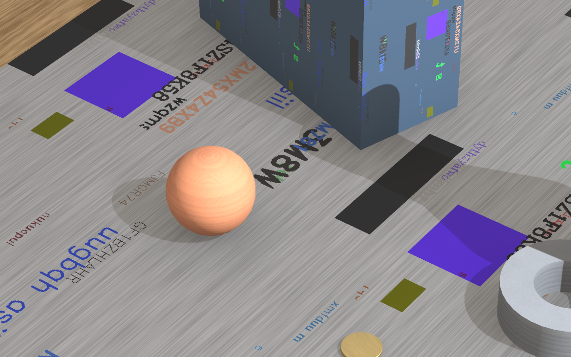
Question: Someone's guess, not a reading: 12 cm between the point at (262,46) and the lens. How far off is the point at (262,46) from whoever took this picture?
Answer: approx. 103.2 cm

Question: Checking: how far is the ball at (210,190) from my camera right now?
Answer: approx. 90.8 cm

